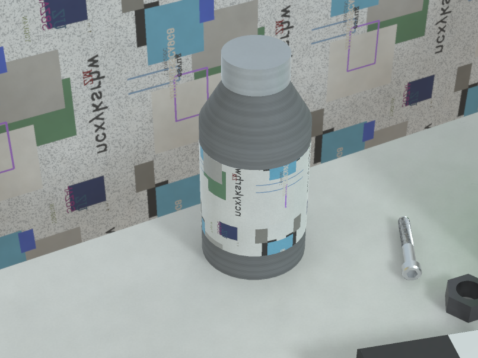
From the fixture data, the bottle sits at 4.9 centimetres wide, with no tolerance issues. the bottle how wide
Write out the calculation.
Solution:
True span ≈ 4.9 cm (your figure)
No estimate is needed, so the answer is 4.9 cm.
